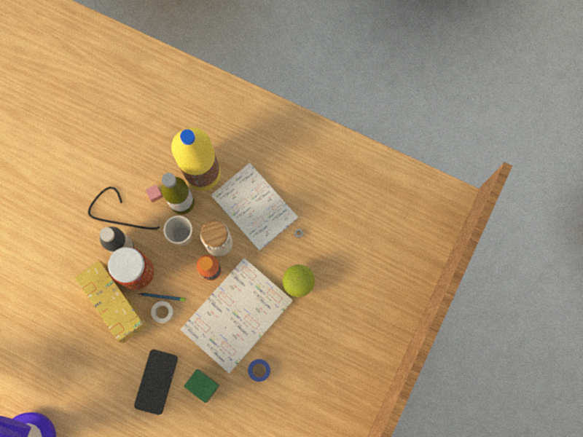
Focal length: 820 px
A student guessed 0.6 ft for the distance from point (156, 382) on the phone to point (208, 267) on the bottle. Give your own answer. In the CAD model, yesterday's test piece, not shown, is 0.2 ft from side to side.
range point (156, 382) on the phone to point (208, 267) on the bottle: 1 ft
